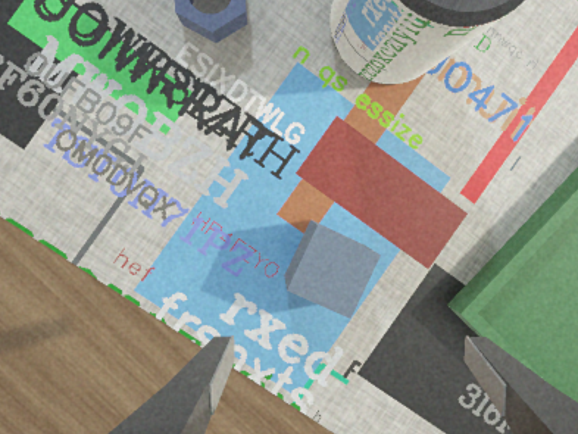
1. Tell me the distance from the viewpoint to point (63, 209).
0.269 m.
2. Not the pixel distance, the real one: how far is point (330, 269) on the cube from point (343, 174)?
0.067 m.
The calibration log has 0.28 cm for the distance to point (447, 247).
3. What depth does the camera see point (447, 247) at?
That 0.28 cm doesn't fit this picture. I'd estimate 0.282 m.
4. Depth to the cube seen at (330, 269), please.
0.24 m.
